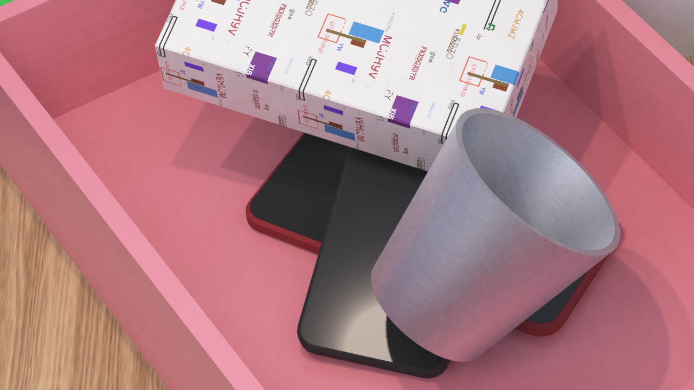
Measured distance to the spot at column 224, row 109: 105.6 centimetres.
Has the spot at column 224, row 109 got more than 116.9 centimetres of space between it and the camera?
nope
